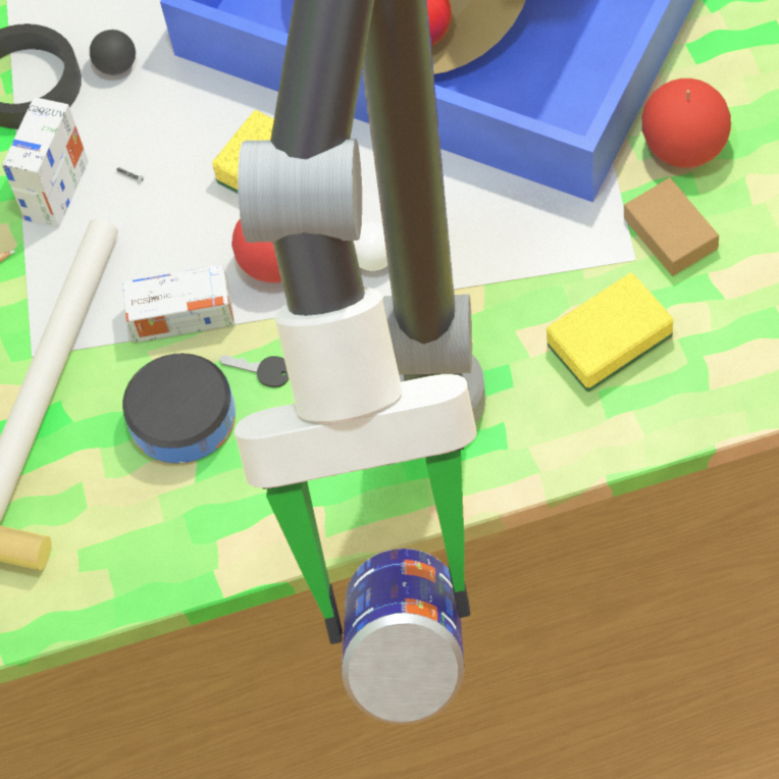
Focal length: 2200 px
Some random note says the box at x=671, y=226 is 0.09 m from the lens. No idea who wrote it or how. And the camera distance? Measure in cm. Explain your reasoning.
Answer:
True size ≈ 7.6 cm
Edge pixels: (643, 193), (699, 259)
Size in the image = sqrt((699 - 643)^2 + (259 - 193)^2) = 87 px
Distance from the camera = focal length * true size / size in the image = 2200 * 7.6 / 87 = 192.2 cm
